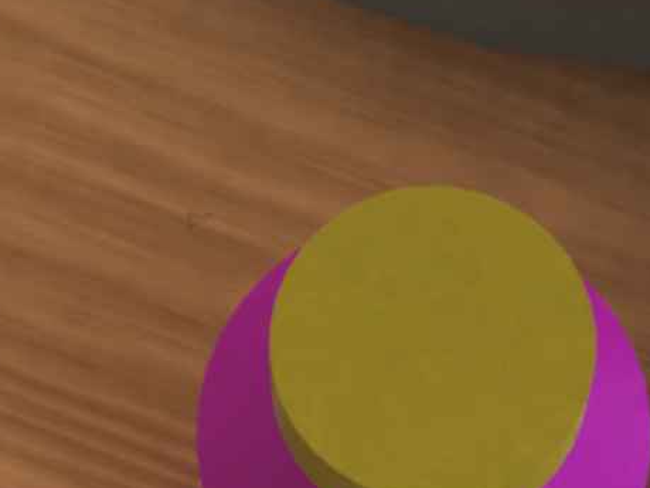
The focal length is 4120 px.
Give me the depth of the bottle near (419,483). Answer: around 373 mm
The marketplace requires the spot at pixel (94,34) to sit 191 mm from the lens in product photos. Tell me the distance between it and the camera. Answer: around 505 mm
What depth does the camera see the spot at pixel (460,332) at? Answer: around 377 mm
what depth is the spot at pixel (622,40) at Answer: around 485 mm
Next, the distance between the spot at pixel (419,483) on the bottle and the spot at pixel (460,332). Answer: around 15 mm
